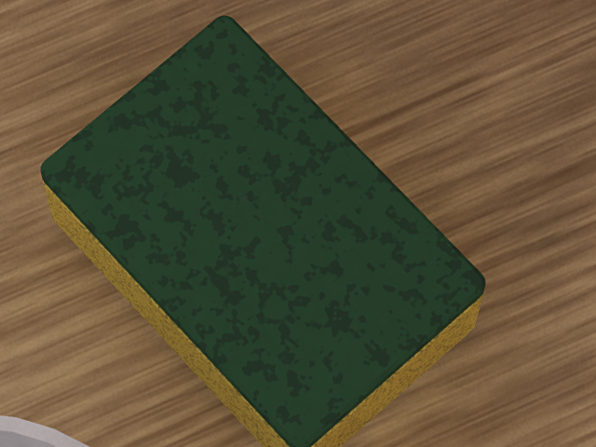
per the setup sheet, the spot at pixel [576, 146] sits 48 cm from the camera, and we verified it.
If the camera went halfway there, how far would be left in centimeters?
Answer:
24
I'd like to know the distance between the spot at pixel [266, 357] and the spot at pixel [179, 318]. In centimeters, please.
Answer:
1.6
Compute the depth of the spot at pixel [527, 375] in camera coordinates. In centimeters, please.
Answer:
46.6
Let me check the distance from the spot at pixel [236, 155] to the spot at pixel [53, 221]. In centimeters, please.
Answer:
4.3
